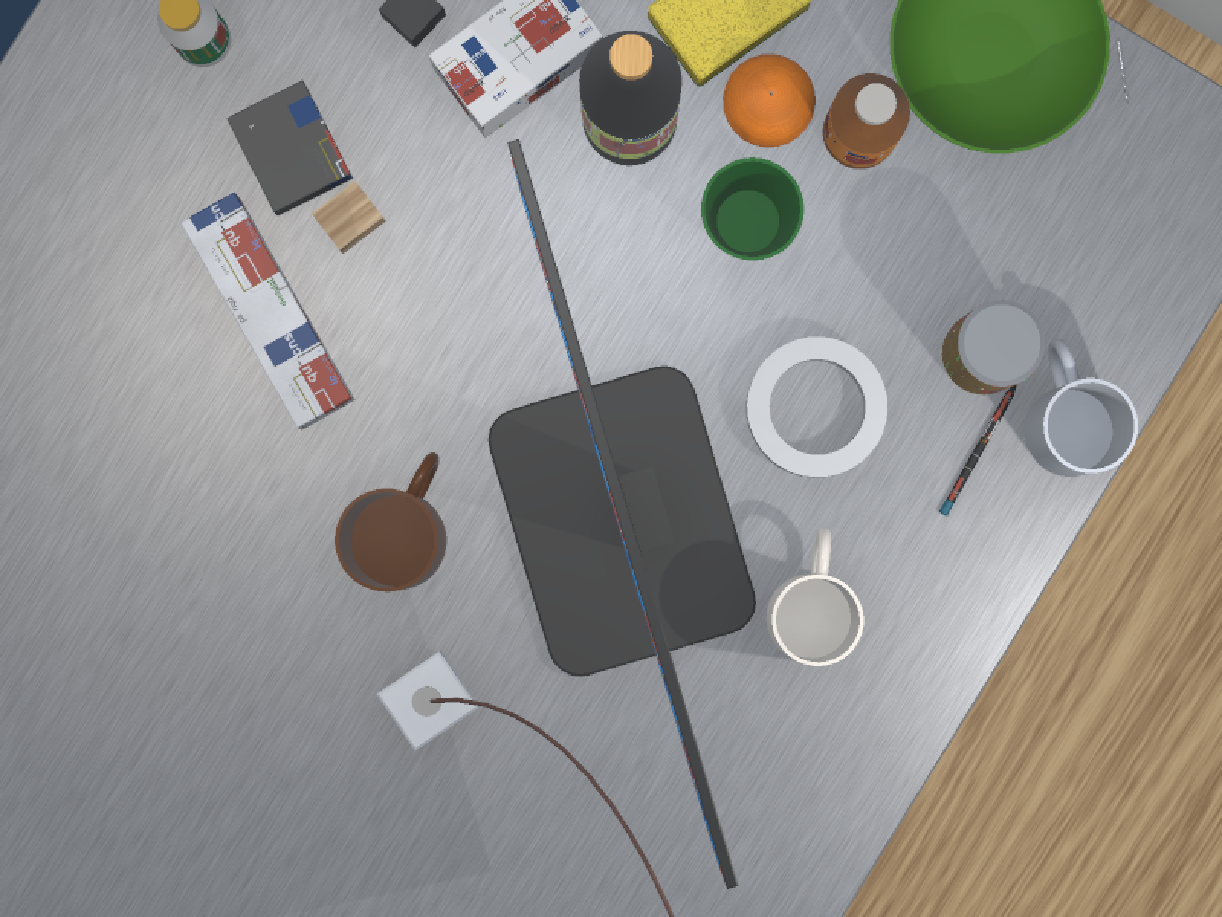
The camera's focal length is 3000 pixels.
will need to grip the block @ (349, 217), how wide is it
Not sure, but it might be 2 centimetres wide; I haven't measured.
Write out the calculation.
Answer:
Distance from the camera ≈ 236.7 cm
Opposite edges: (327, 234), (370, 200)
Size in pixels = √((370 - 327)² + (234 - 200)²) = 55 px
Physical size = distance from the camera · size in pixels / focal length = 236.7 · 55 / 3000 = 4.3 cm
